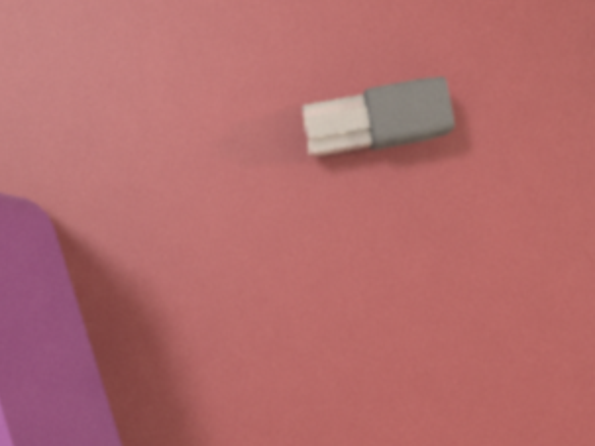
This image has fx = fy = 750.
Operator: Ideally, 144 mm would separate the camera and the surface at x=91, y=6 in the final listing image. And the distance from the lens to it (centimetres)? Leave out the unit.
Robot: 19.5
